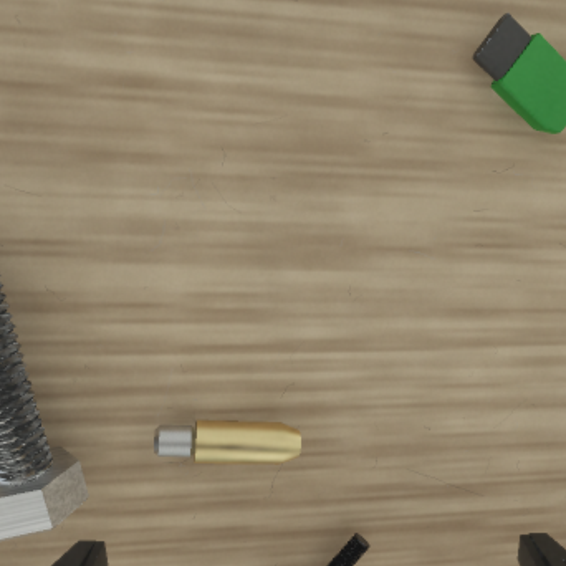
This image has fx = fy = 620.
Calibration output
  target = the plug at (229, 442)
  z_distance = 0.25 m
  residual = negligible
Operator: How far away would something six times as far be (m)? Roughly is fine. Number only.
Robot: 1.5
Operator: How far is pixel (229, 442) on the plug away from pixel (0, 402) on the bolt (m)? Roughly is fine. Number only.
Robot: 0.09
